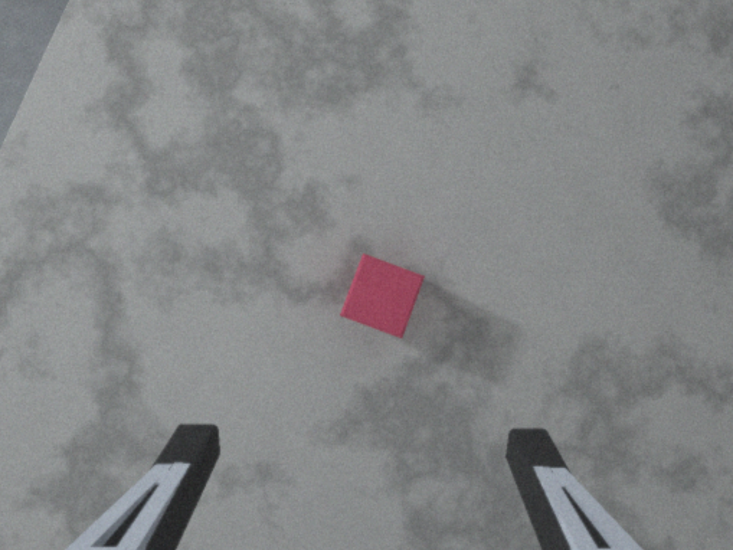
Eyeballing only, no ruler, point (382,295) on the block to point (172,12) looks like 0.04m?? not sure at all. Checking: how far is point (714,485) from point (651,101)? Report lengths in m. around 0.193m
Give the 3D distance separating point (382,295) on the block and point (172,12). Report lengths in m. around 0.176m
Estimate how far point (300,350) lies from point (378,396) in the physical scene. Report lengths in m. around 0.043m
